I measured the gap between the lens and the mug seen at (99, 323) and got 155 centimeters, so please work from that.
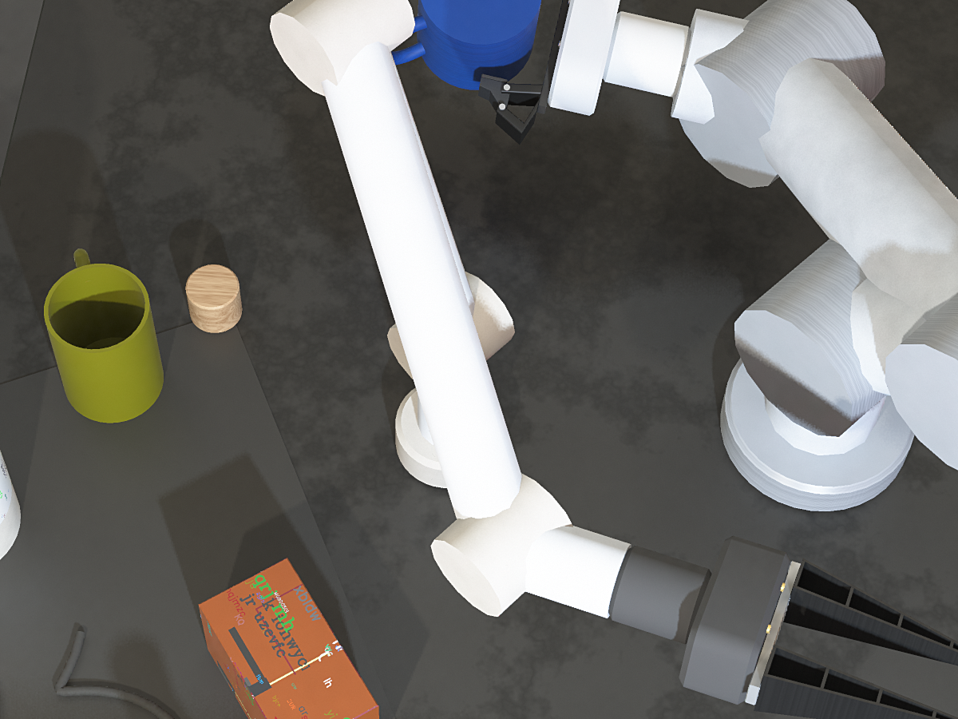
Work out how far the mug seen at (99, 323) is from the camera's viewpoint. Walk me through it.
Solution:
Distance from the camera = 155.0 cm (from the question)
Answer: 155.0 cm
